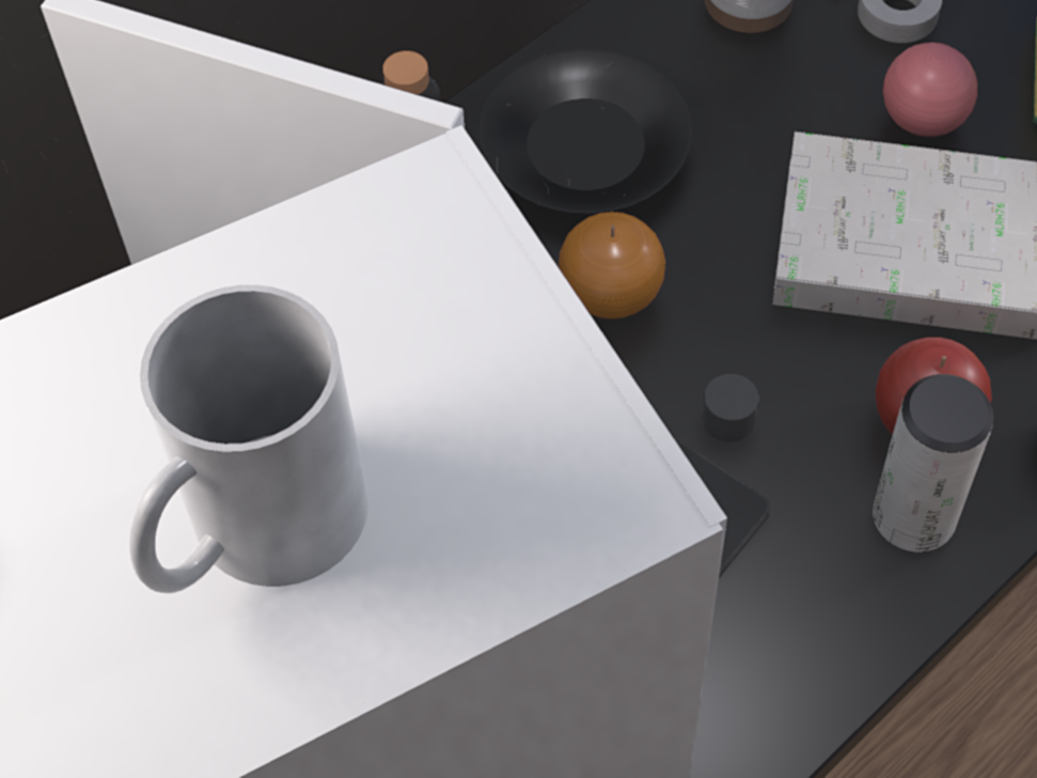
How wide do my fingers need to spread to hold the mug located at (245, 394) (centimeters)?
about 7.6 cm

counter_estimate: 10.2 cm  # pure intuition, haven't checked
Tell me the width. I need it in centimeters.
about 7.6 cm

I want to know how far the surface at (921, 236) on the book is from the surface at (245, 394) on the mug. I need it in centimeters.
about 61 cm

